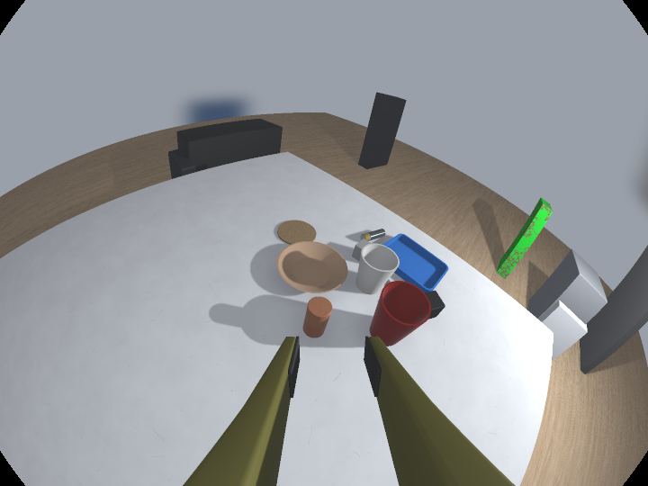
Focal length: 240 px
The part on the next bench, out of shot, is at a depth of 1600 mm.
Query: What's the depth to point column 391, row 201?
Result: It's roughly 2326 mm from the lens.
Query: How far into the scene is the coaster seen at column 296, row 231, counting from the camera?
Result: Depth: 565 mm.
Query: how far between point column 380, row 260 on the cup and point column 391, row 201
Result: The distance is about 1991 mm.
